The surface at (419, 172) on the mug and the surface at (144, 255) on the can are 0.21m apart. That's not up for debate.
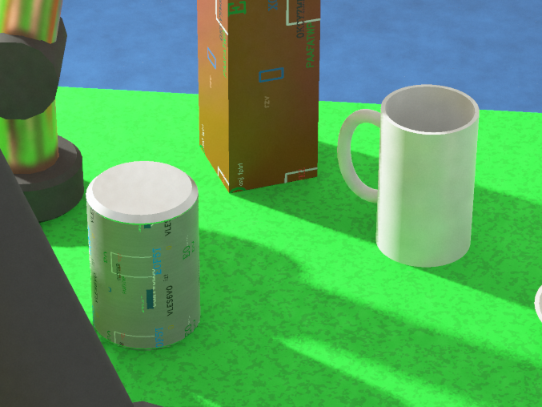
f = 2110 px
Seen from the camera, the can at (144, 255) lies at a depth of 1.36m.
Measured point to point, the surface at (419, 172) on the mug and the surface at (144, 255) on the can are 0.21m apart.
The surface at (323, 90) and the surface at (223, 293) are 2.11m apart.
